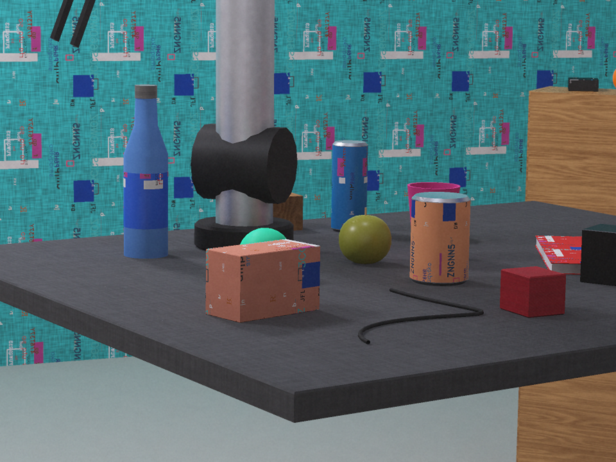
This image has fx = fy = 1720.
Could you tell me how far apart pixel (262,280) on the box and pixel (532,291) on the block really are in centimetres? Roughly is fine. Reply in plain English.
Going straight from pixel (262,280) on the box to pixel (532,291) on the block covers 31 cm.

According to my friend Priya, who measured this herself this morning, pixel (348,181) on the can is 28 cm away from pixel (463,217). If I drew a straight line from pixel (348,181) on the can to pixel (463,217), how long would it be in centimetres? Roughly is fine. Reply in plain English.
The Euclidean distance from pixel (348,181) on the can to pixel (463,217) measures 28 cm.

